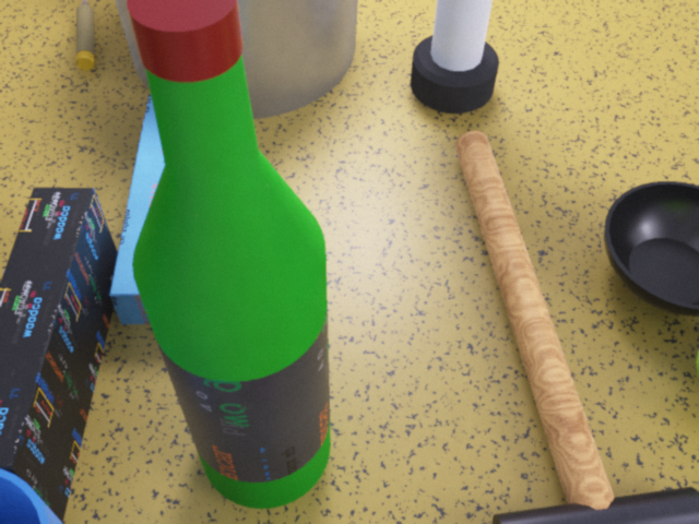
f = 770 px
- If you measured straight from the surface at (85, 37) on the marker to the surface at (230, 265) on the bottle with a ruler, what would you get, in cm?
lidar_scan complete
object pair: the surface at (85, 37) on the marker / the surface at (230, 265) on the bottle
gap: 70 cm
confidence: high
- 70 cm
